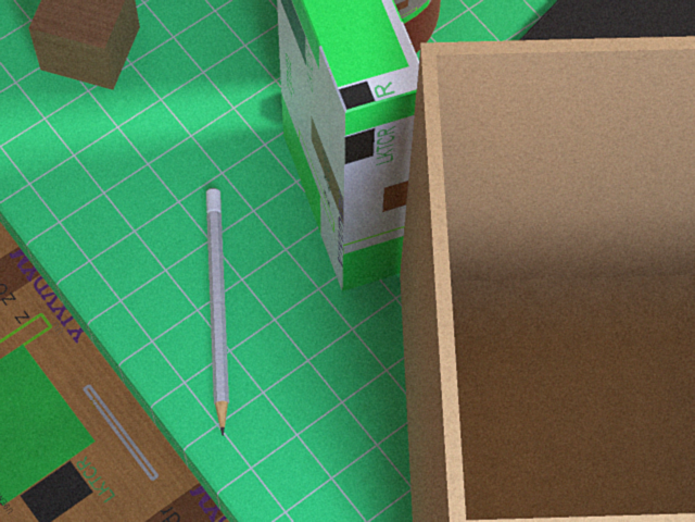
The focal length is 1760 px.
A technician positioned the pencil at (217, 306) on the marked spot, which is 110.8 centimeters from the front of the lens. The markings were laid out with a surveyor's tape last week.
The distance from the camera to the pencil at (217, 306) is 110.8 centimeters.
